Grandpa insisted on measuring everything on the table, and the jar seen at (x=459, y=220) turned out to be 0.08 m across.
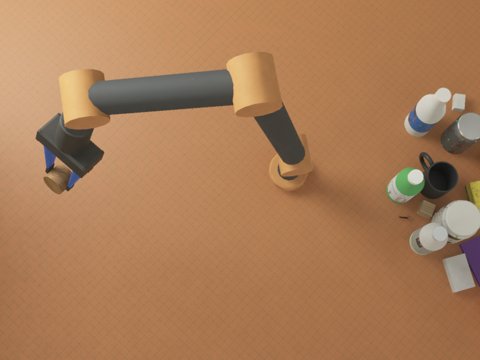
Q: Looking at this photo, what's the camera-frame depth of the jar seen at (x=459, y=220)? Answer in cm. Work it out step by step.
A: Physical span ≈ 8.0 cm, as given
Edge pixels: (445, 228), (478, 208)
Span in the image = √((478 - 445)² + (228 - 208)²) = 39 px
Focal length ≈ 790 px
Depth = focal length × physical span / span in the image = 790 × 8.0 / 39 = 162.1 cm
